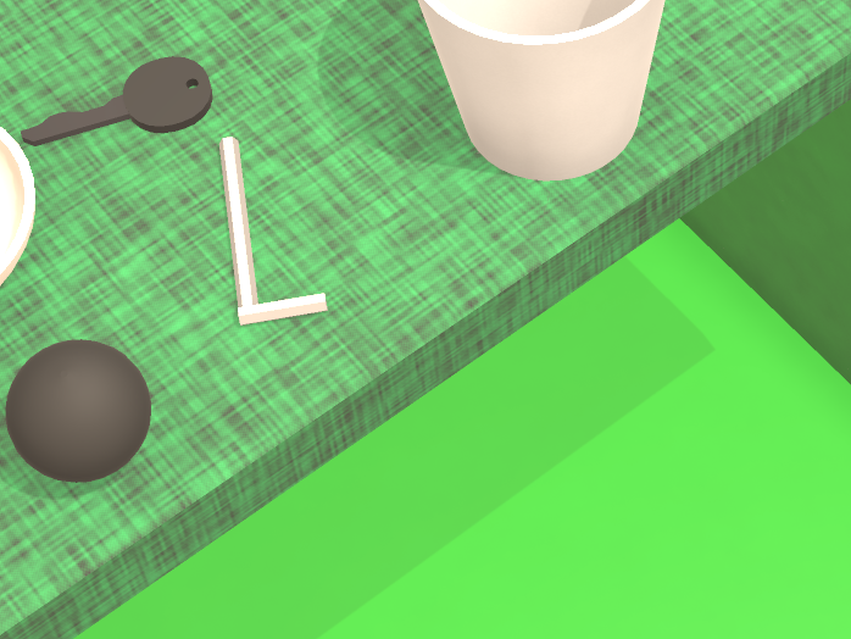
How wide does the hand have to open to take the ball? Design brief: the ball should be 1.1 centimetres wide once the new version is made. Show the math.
Distance ≈ 66.8 cm
Endpoints: (27, 462), (129, 359)
Apparent span = √((129 − 27)² + (462 − 359)²) = 145 px
Focal length ≈ 2420 px
Physical span = distance × apparent span / focal length = 66.8 × 145 / 2420 = 4.0 cm
